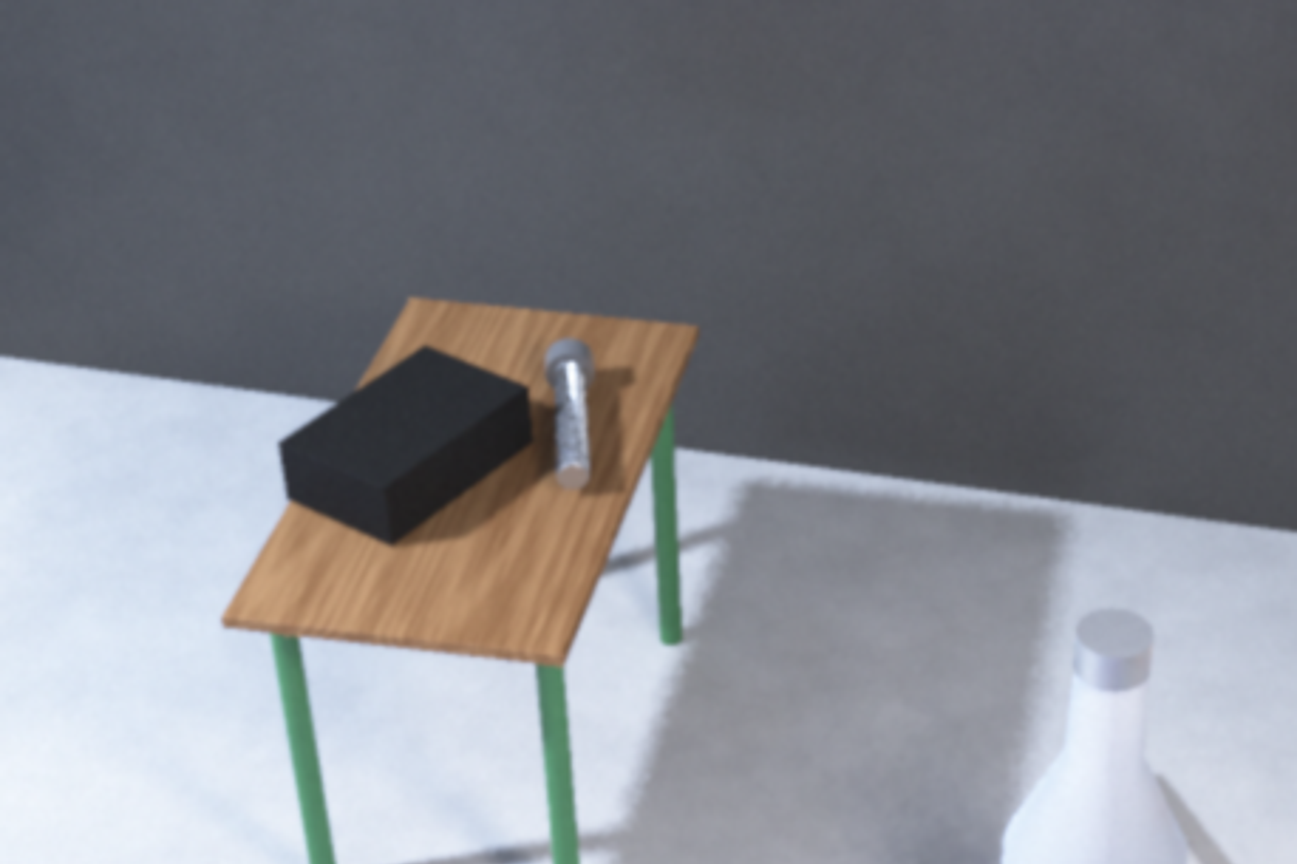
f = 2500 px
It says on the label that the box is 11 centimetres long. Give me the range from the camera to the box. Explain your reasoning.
Physical size ≈ 11.0 cm (your figure)
Edge pixels: (312, 509), (505, 380)
Apparent size = √((505 - 312)² + (509 - 380)²) = 232 px
Distance from the camera = focal length · physical size / apparent size = 2500 · 11.0 / 232 = 118.5 cm
